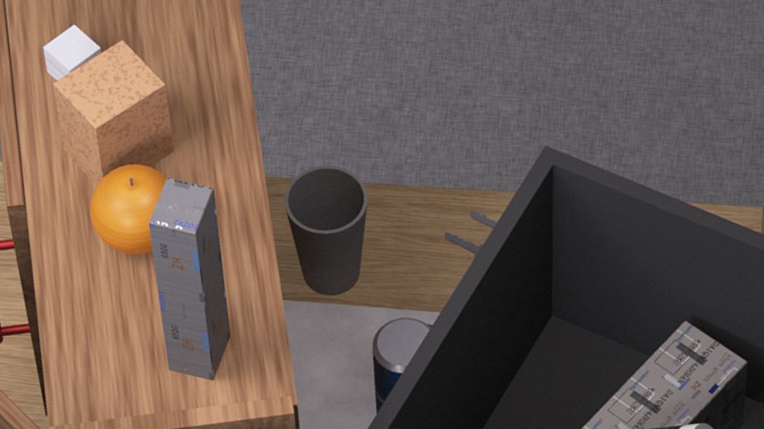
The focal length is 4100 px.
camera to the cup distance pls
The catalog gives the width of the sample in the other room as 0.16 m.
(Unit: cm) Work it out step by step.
Physical size ~ 6.2 cm
Edges: (290, 226), (363, 233)
Size in the image = sqrt((363 - 290)**2 + (233 - 226)**2) = 73 px
Distance = focal length * physical size / size in the image = 4100 * 6.2 / 73 = 348.2 cm
